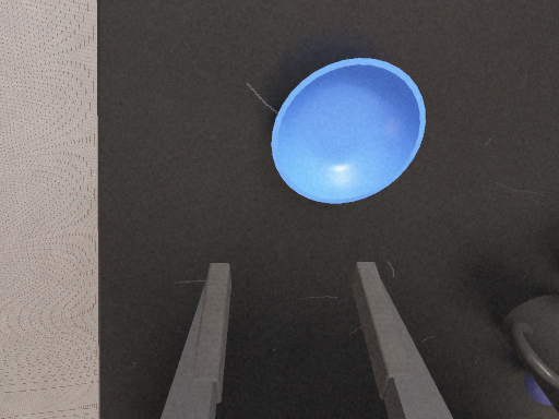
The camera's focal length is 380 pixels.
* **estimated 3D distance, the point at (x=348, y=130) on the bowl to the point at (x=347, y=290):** 0.148 meters.
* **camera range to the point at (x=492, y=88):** 0.223 meters.
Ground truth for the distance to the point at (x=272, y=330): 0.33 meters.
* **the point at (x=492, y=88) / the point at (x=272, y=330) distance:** 0.245 meters.
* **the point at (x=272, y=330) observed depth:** 0.33 meters.
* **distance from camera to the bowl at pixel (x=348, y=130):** 0.22 meters.
